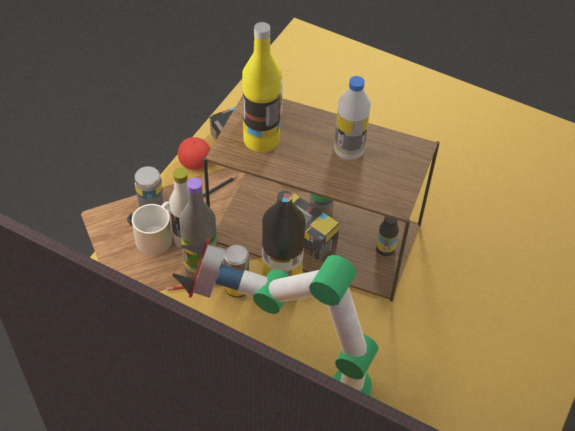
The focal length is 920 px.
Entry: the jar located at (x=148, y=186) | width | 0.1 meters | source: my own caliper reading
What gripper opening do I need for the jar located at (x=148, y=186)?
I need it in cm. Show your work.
Actual span ≈ 10.0 cm (from the question)
Answer: 10.0 cm
